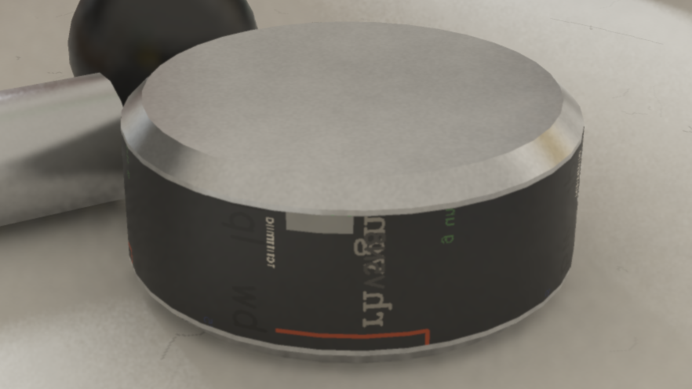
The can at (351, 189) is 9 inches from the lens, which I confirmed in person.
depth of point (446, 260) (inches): 9
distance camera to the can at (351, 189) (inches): 9
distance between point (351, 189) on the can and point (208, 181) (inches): 1
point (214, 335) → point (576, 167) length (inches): 3
